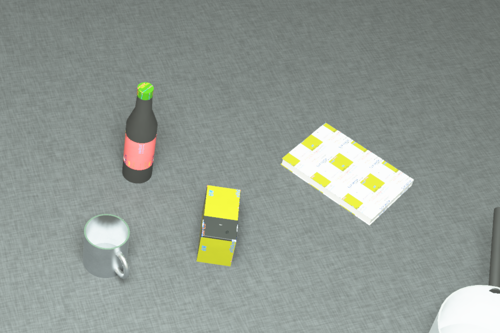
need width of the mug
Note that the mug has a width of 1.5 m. I think there's been a mix-up: it looks like 0.08 m, not 1.5 m.
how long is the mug 0.12 m
